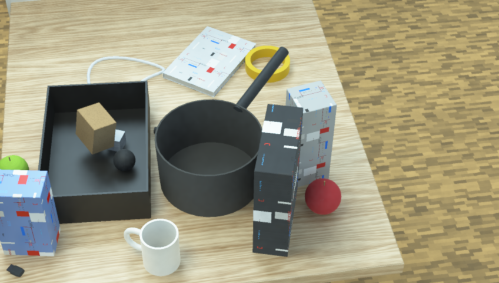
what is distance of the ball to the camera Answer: 1.65 meters.
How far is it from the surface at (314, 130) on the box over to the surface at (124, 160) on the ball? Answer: 0.37 meters.
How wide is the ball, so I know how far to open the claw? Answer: 0.04 meters.
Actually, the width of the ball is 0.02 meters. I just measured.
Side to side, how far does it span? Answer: 0.02 meters.
